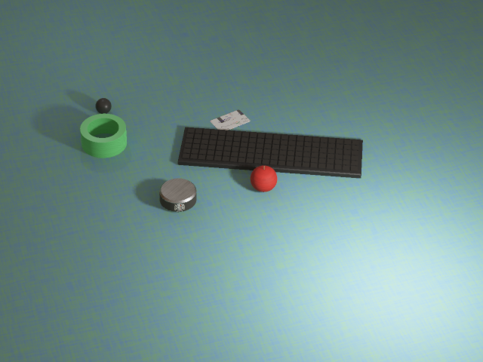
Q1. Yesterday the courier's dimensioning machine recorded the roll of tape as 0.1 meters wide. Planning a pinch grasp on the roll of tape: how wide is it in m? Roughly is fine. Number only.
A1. 0.1

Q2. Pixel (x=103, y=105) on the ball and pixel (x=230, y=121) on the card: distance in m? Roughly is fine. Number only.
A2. 0.3

